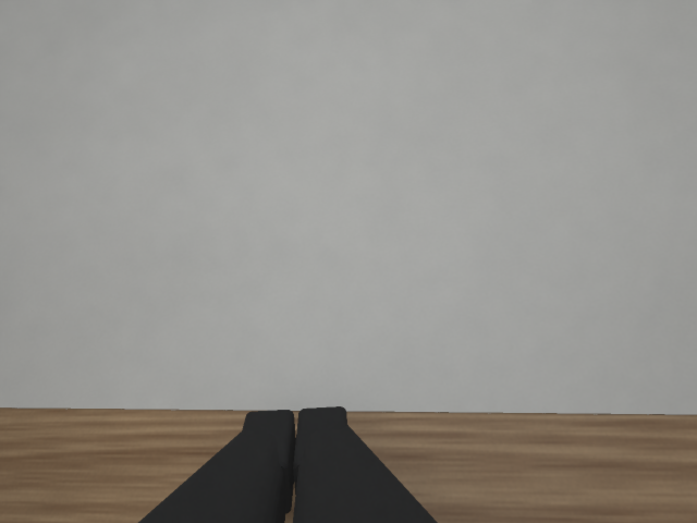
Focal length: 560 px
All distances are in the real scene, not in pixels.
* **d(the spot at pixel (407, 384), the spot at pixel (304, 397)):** 2.3 centimeters.
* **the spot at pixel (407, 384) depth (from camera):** 12 centimeters.
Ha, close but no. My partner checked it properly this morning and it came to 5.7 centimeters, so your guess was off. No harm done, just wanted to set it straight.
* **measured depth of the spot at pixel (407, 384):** 5.7 centimeters.
